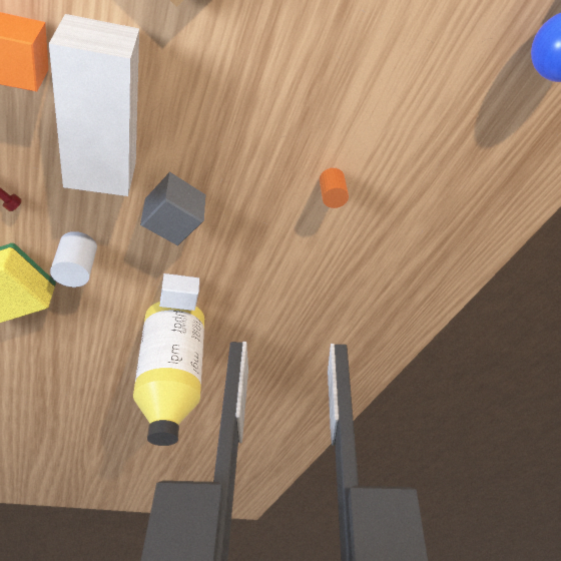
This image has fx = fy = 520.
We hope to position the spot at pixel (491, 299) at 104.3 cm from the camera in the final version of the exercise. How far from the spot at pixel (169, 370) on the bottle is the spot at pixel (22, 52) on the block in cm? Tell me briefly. I'd say 30.7 cm.
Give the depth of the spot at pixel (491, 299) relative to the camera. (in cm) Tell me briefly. It's 180.5 cm away.
